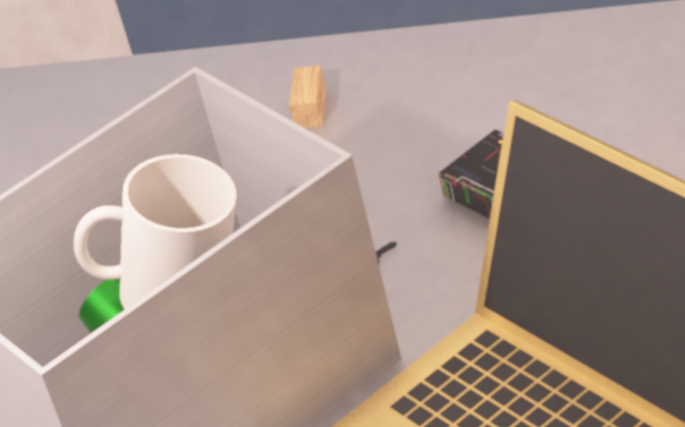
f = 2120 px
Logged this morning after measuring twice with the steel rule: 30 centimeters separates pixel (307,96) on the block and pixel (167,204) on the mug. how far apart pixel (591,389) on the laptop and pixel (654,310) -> Pixel (591,389) on the laptop and pixel (654,310) are 7 centimeters apart.
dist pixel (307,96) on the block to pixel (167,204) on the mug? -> The vector from pixel (307,96) on the block to pixel (167,204) on the mug has a length of 30 centimeters.
